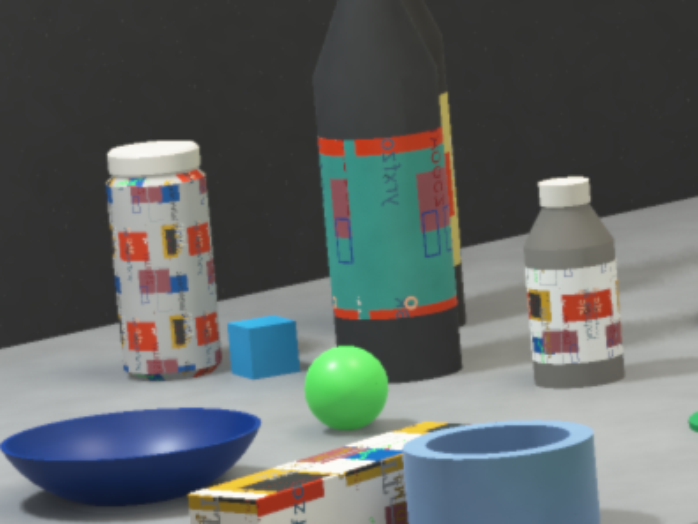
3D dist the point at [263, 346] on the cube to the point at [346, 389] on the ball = 23 cm
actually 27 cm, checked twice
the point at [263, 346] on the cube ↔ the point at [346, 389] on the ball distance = 27 cm
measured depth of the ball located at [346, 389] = 369 cm
